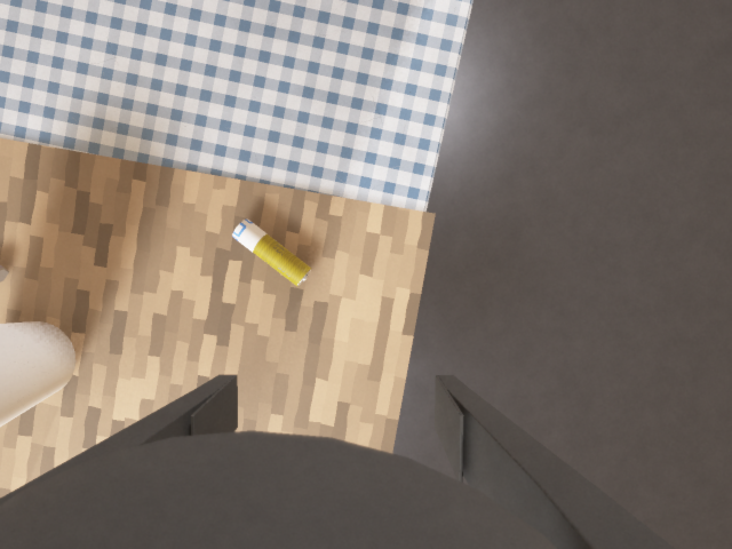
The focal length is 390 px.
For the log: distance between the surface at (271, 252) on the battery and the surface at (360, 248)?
It comes to 6 cm.
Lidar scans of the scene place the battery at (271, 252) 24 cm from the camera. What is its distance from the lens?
Based on your figure, 24 cm.
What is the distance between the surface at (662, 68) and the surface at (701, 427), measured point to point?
It comes to 104 cm.
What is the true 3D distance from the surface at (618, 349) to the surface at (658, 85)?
Straight line: 75 cm.
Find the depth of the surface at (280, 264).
It's 24 cm away.
